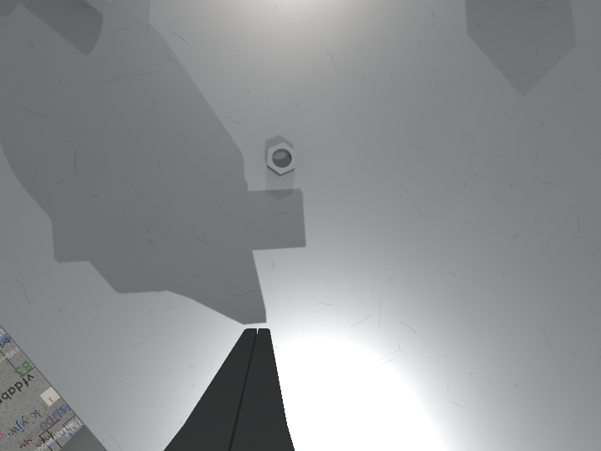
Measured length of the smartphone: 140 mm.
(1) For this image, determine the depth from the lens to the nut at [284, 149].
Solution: 154 mm
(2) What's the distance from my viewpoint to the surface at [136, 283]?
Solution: 151 mm
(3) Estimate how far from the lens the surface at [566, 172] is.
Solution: 174 mm
